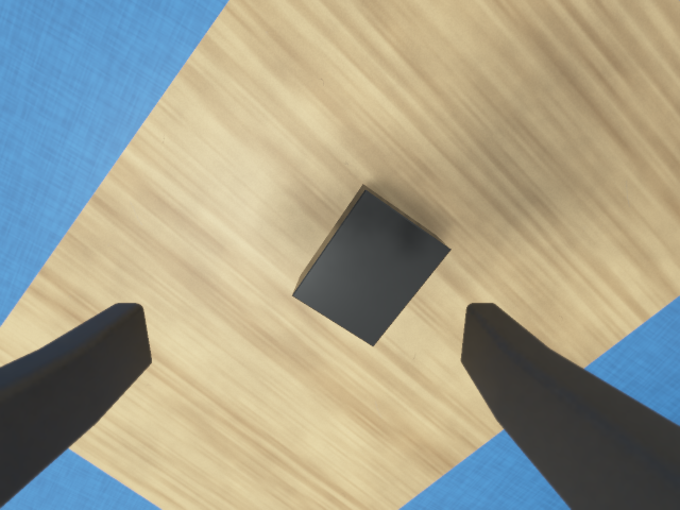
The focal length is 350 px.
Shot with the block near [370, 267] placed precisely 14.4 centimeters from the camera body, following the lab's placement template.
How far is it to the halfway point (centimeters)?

7.2 centimeters

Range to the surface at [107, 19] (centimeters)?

approx. 14.7 centimeters

